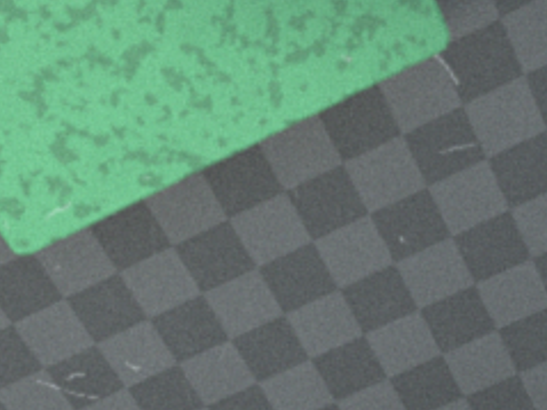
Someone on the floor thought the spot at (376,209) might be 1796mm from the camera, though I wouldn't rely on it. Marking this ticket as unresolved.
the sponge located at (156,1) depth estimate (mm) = 172
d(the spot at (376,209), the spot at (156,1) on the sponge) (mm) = 92
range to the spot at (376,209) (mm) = 236
